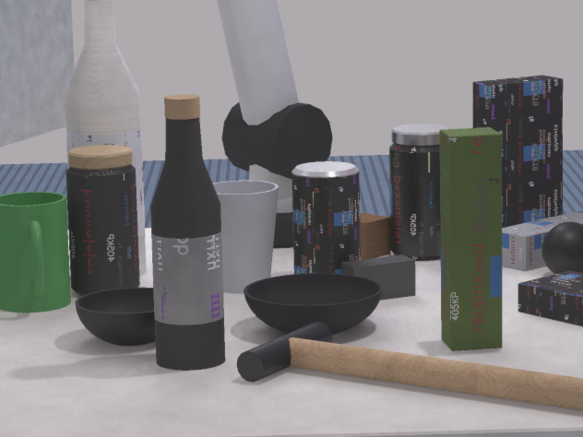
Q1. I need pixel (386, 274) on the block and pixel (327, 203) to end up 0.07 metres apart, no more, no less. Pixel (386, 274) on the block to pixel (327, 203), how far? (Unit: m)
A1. 0.09 metres

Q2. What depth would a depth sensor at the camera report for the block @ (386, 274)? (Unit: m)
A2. 1.98 metres

